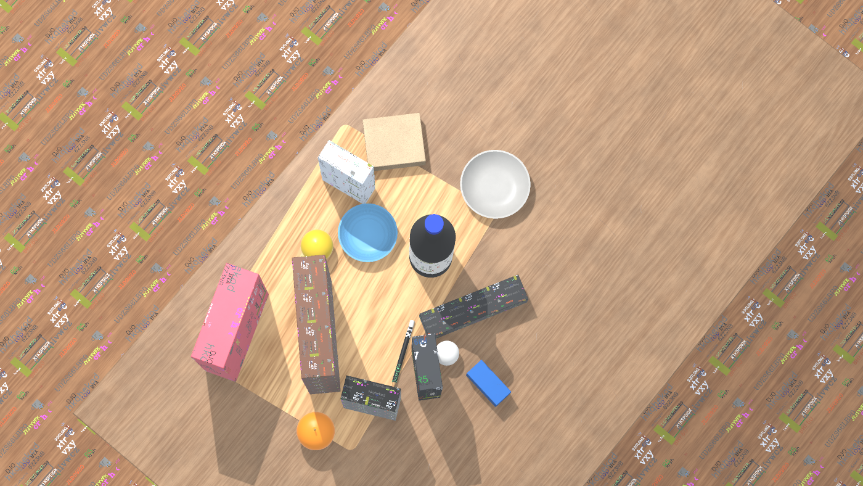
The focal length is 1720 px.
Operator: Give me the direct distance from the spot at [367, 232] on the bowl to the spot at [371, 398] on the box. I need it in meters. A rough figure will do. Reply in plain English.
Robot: The straight-line distance between the spot at [367, 232] on the bowl and the spot at [371, 398] on the box is 0.4 metres.
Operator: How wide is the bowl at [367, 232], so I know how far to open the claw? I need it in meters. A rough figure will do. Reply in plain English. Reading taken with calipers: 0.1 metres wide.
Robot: The span of the bowl at [367, 232] from edge to edge is 0.1 metres.
